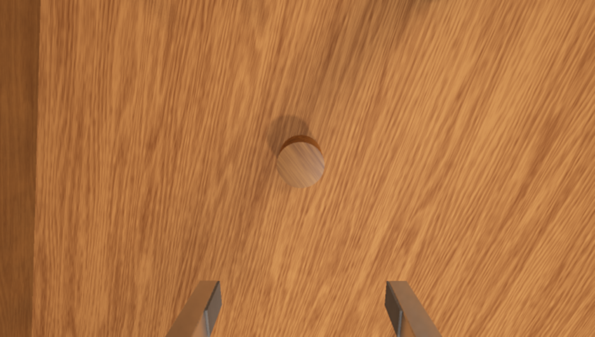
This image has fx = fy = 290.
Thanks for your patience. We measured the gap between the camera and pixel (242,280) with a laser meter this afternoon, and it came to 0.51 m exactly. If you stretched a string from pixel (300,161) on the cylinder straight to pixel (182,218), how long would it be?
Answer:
Roughly 0.233 m
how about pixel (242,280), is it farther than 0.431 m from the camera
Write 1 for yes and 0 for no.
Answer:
1
